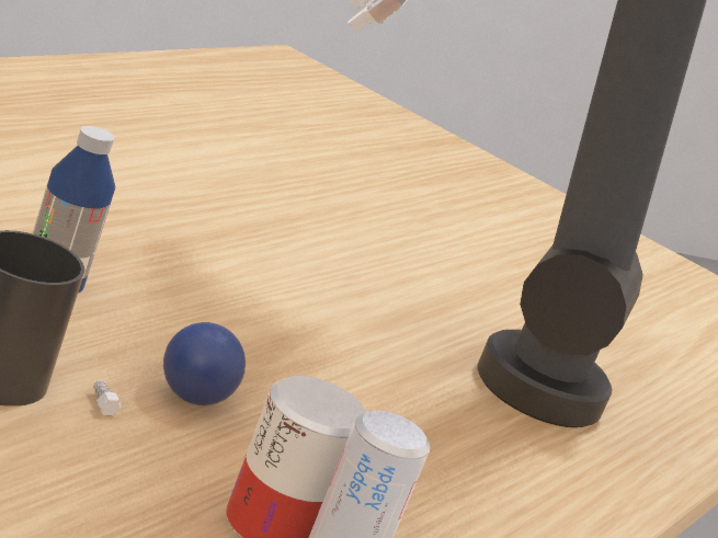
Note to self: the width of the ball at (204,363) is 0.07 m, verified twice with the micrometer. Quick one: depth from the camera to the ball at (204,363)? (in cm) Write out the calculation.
Actual span = 7.0 cm (given)
Opposite edges: (163, 363), (244, 363)
Span in the image = 244 - 163 = 81 px
Focal length: about 1510 px
Depth = focal length * actual span / span in the image = 1510 * 7.0 / 81 = 130.5 cm
